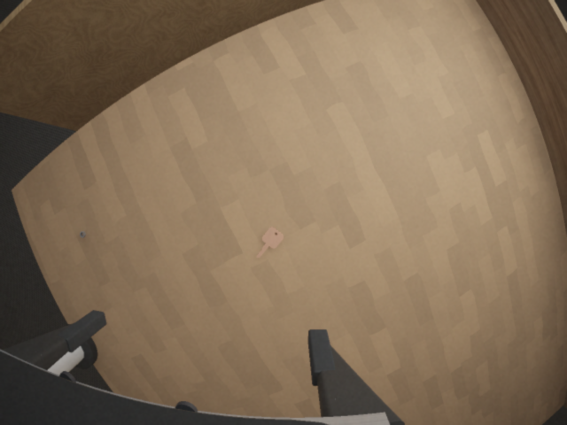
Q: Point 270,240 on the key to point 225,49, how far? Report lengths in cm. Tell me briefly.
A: Around 29.2cm, point to point.
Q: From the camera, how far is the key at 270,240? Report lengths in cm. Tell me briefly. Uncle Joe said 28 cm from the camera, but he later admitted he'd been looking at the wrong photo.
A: 40.8cm or so.
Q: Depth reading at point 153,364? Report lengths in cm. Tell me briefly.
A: Roughly 42.8cm from the viewpoint.
